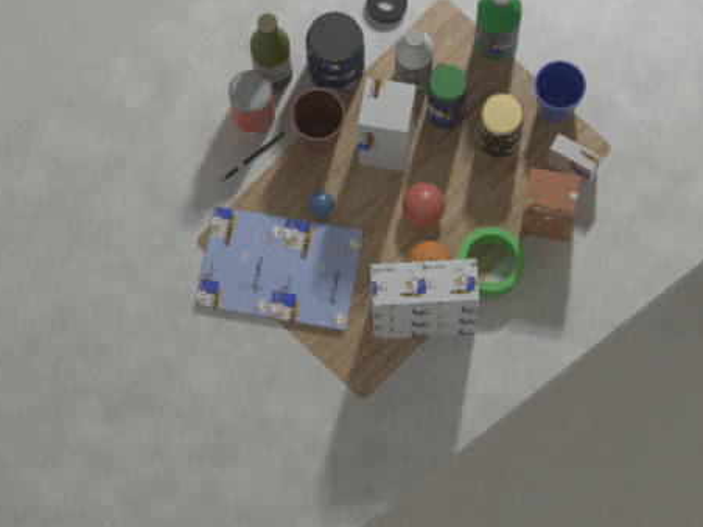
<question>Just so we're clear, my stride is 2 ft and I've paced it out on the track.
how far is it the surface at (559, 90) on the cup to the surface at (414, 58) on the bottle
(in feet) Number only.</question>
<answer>0.8</answer>
